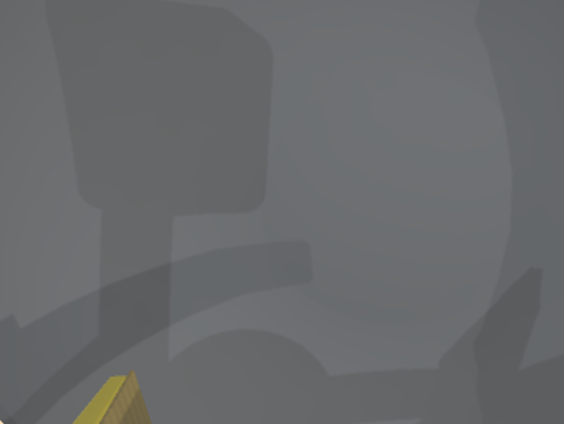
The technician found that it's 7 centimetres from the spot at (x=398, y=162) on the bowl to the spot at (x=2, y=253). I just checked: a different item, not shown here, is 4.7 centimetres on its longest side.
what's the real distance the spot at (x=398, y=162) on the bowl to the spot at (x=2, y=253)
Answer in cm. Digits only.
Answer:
7
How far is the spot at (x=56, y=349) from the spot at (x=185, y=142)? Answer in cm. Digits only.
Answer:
4.4
